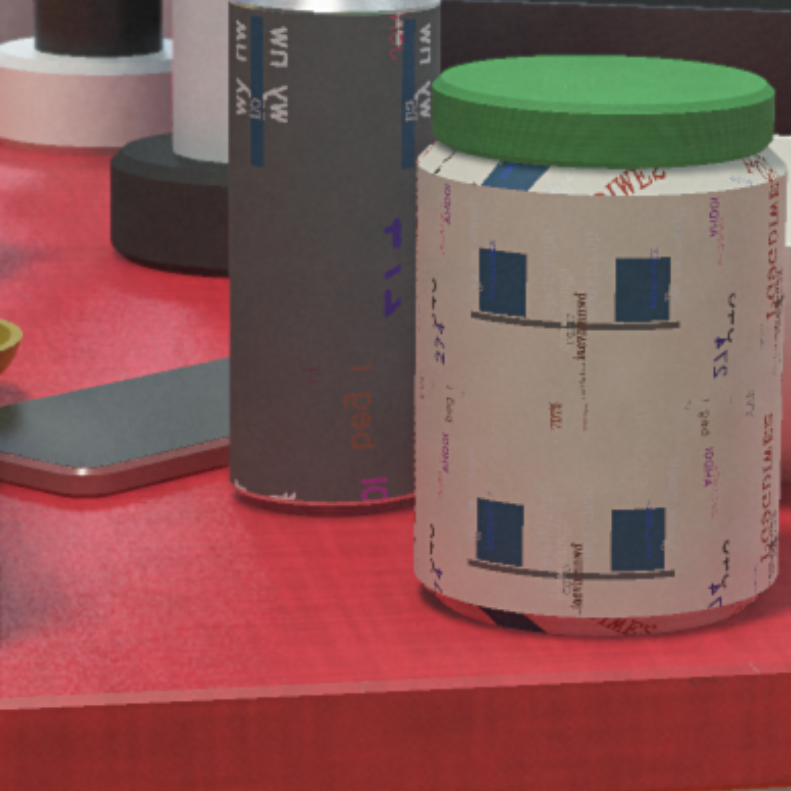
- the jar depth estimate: 973 mm.
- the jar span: 139 mm.
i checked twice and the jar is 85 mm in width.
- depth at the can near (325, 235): 1077 mm.
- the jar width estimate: 85 mm.
